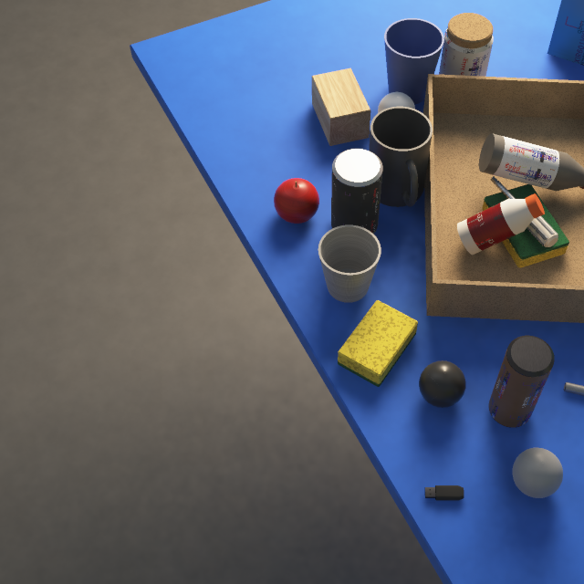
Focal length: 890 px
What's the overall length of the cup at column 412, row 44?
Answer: about 11.3 cm
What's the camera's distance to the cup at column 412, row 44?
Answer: about 137.6 cm
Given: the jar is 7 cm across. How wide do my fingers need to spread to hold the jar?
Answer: 7 cm
